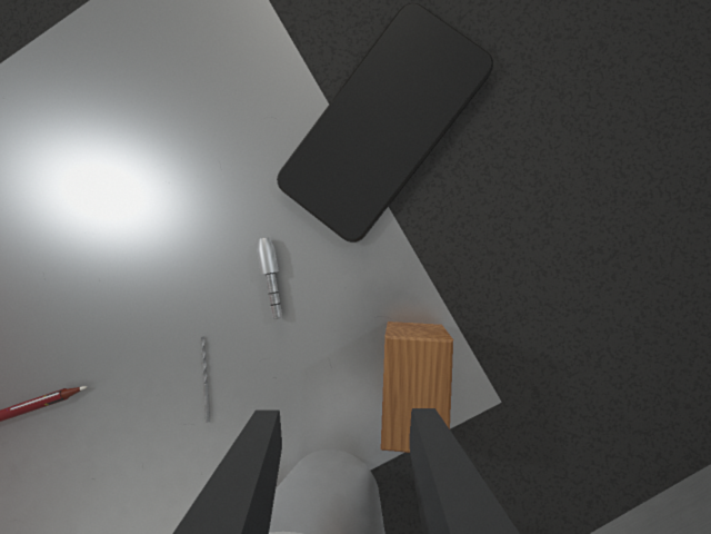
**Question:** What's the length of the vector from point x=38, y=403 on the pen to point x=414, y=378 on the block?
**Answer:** Approximately 26.2 centimetres.

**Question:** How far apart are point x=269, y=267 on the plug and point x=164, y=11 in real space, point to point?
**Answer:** Around 19.2 centimetres.

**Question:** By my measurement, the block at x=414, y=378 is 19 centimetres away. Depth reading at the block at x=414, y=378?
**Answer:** Depth: 19 centimetres.

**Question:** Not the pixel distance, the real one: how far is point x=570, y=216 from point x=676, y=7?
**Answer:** I get 13.5 centimetres.

